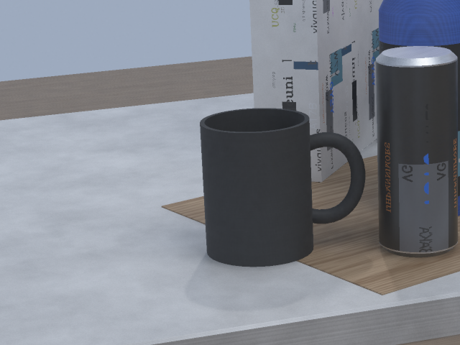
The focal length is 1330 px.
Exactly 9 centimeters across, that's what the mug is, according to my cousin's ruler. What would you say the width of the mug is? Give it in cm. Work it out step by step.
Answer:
True size = 9.0 cm (given)
There's nothing to calculate: the width is 9.0 cm.
